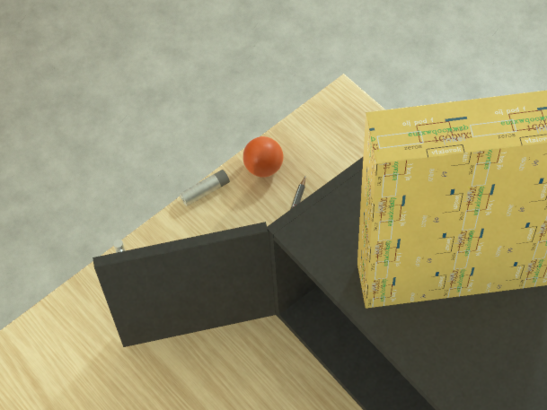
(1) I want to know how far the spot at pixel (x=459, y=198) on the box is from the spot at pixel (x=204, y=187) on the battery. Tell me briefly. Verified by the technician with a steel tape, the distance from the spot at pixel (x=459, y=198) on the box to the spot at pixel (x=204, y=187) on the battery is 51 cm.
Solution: 51 cm
